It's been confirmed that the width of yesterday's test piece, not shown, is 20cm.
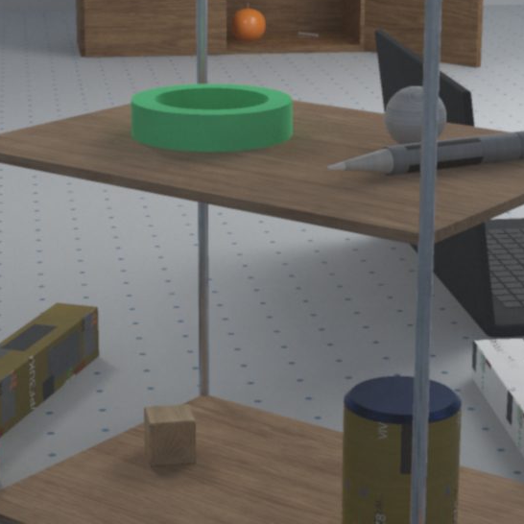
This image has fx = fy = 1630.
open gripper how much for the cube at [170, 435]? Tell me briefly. The cube at [170, 435]: about 3.7cm.
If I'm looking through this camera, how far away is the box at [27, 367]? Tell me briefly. Maybe 127.6cm.
